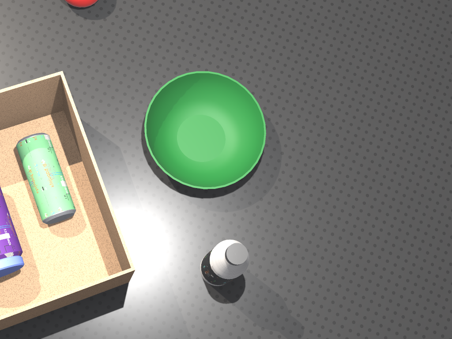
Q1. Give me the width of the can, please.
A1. about 2 inches

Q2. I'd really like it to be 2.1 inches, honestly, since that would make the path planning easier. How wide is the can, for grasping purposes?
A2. about 2 inches

